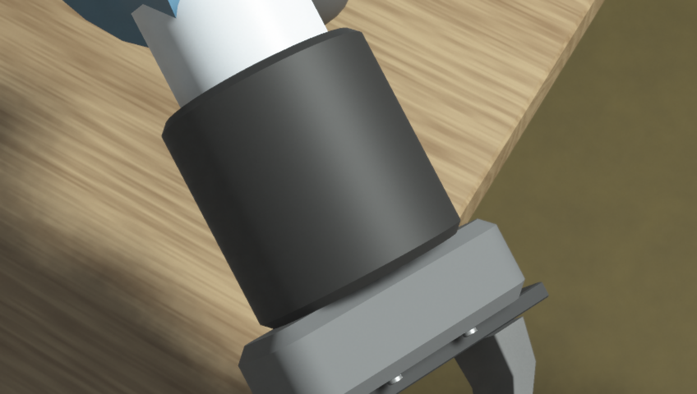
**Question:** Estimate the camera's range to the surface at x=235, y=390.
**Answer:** 548 mm

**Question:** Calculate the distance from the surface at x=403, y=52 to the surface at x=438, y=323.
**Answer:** 228 mm

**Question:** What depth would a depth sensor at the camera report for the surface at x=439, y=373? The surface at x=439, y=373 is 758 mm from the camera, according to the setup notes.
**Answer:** 758 mm

